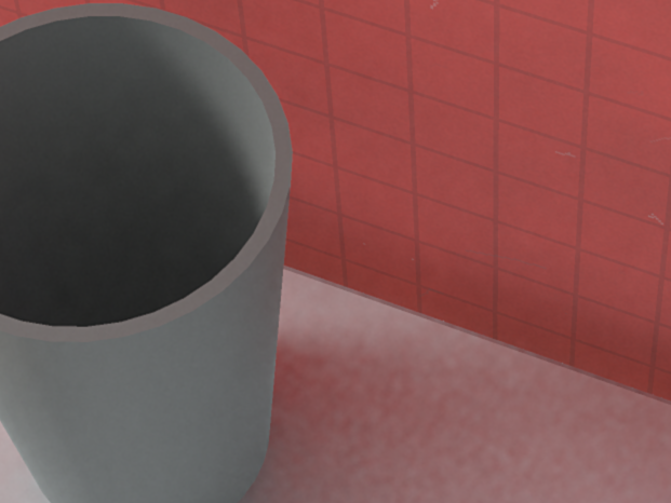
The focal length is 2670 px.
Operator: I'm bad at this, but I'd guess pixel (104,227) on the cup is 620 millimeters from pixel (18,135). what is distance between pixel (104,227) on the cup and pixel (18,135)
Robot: 36 millimeters
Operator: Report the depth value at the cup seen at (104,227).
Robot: 536 millimeters
